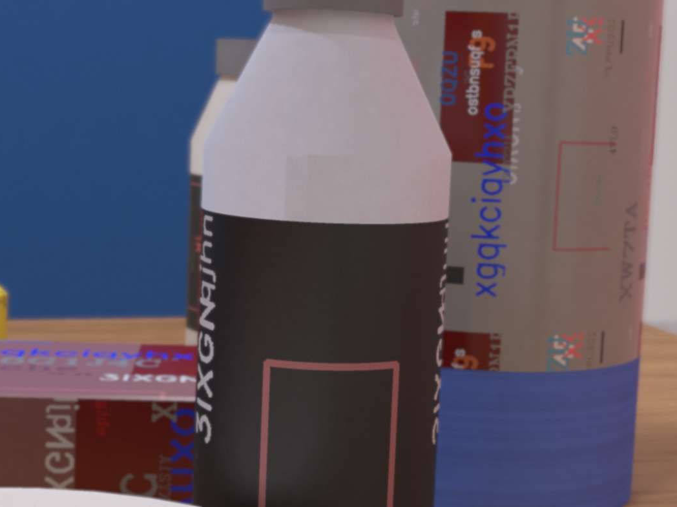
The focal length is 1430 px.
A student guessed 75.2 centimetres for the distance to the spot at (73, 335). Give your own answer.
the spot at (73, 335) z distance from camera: 59.8 centimetres
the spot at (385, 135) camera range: 28.7 centimetres
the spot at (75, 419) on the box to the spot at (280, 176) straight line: 11 centimetres
